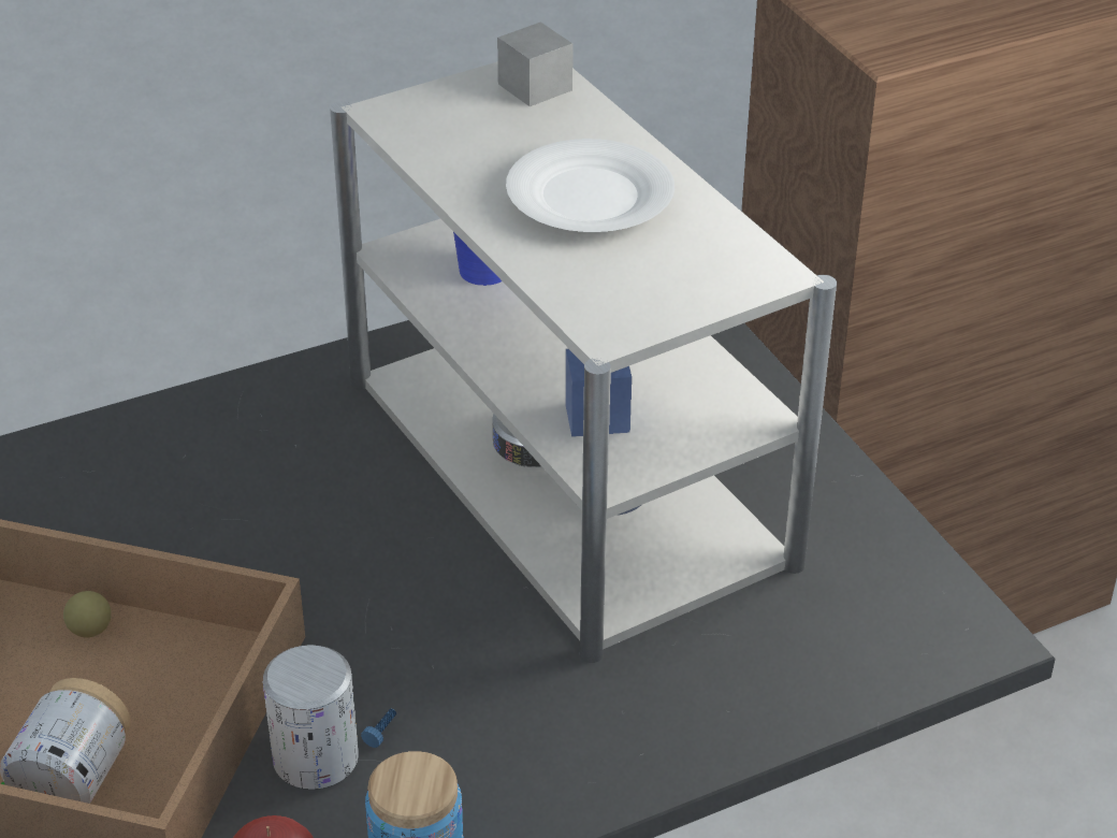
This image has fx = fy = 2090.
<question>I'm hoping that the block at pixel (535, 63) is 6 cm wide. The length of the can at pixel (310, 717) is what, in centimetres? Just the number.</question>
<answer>13</answer>
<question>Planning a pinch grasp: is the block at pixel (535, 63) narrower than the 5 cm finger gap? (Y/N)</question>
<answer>N</answer>
